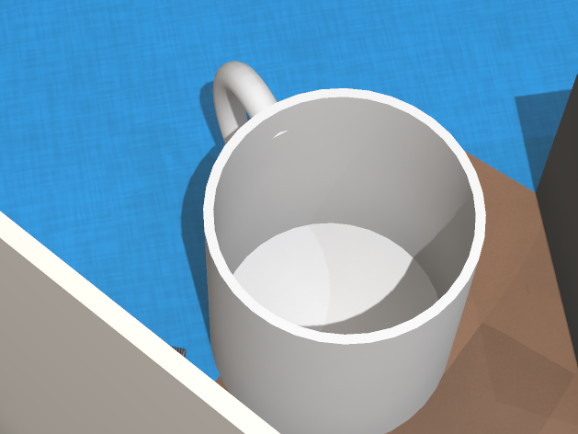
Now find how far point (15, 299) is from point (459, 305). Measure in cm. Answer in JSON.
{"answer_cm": 16.3}
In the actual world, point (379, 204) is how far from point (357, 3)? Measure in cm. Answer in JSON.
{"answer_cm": 10.1}
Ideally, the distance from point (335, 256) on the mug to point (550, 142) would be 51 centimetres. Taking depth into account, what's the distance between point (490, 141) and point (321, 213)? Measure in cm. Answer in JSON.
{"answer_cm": 7.3}
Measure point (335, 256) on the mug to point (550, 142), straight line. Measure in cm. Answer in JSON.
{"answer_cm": 9.3}
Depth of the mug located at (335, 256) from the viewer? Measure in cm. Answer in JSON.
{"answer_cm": 59.5}
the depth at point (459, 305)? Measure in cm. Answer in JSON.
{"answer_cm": 50.9}
